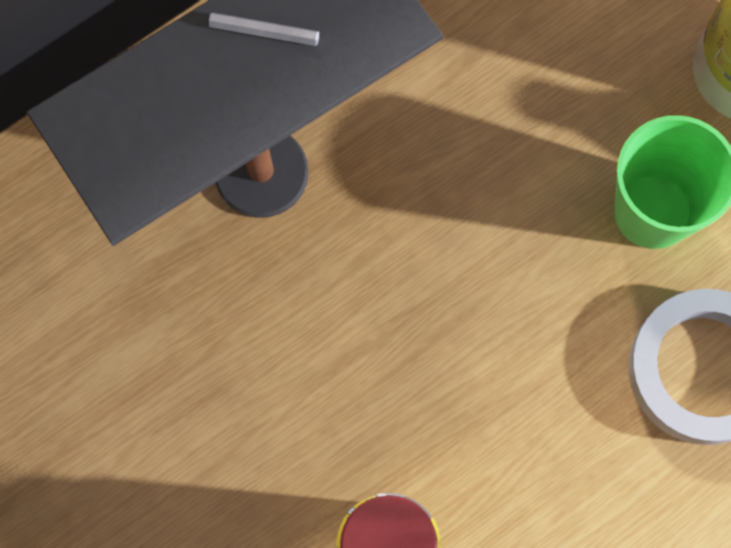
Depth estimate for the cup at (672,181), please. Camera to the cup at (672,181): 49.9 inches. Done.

49.9 inches.

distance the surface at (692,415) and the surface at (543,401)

4.8 inches.

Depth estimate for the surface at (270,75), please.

41.3 inches.

